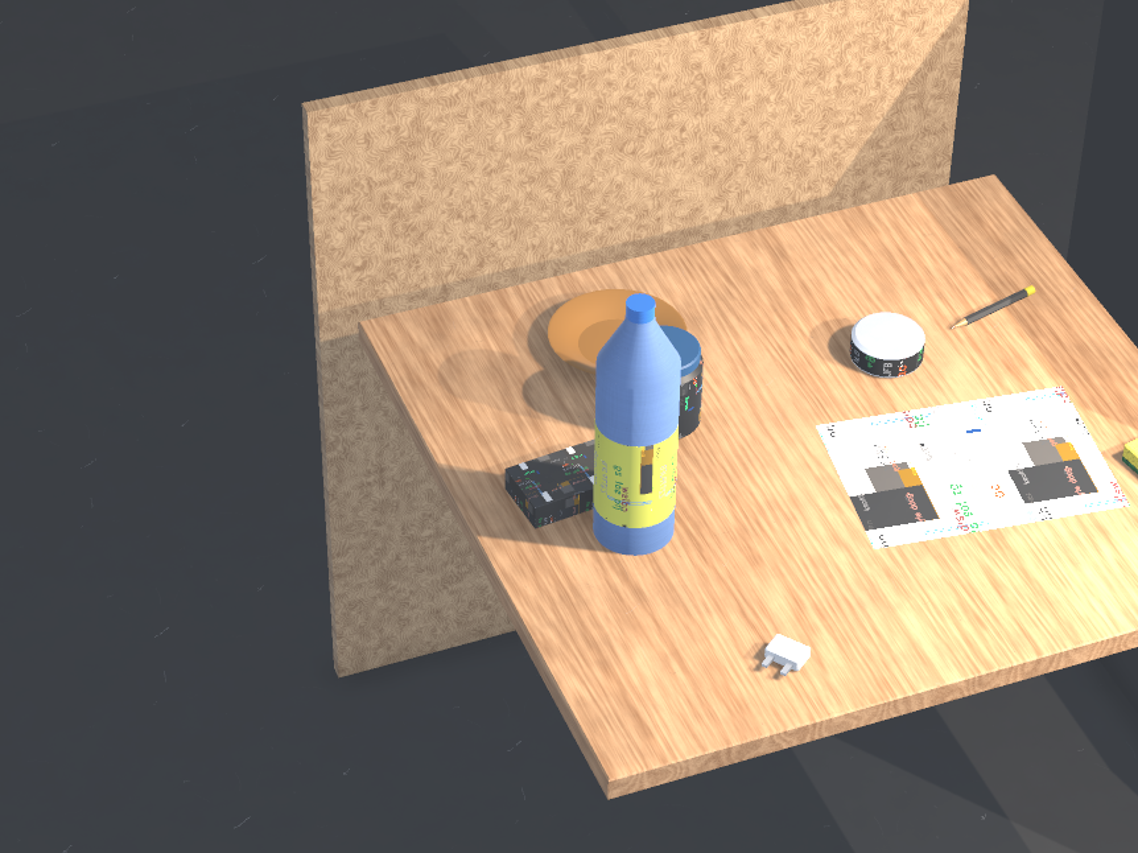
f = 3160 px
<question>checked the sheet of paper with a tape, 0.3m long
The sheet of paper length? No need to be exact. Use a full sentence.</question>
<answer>The span of the sheet of paper along its longest direction is 0.3m.</answer>
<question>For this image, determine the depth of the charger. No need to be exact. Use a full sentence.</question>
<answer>The range from the camera to the charger is 3.3m.</answer>
